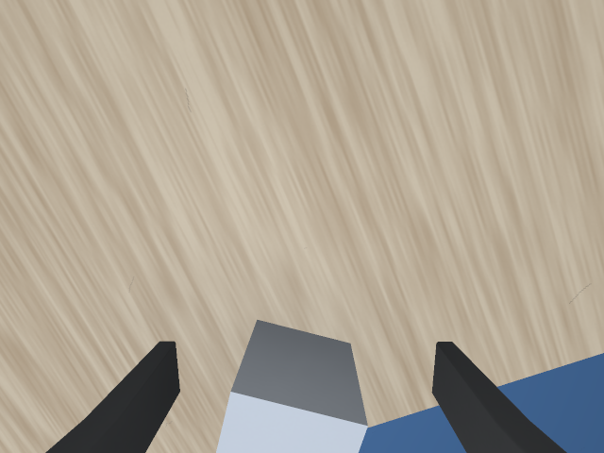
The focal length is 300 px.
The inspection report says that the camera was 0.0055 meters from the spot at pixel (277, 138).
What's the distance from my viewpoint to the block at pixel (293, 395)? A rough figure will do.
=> Close to 0.07 meters.
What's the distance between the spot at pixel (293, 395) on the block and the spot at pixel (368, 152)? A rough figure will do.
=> Around 0.07 meters.
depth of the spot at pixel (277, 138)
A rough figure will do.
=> Roughly 0.09 meters. The 0.0055 meters figure must have the wrong number or unit.
